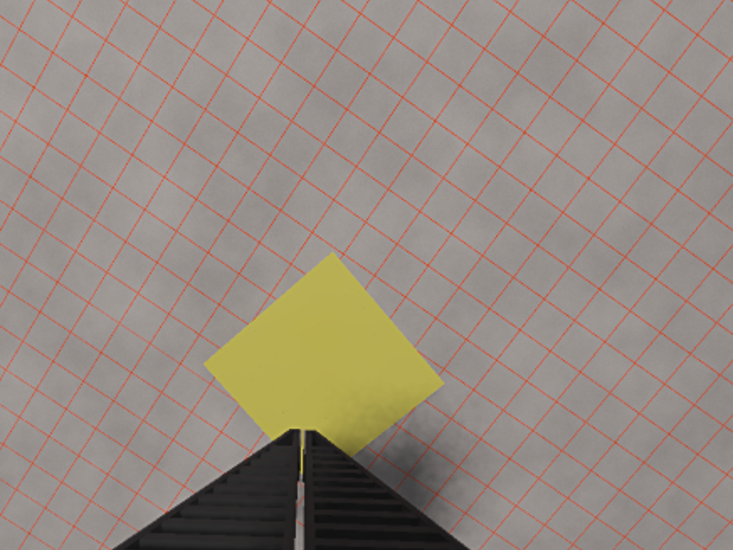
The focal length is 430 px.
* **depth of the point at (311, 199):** 25.1 cm
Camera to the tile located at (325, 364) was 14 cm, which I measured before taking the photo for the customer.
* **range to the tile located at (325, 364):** 14 cm
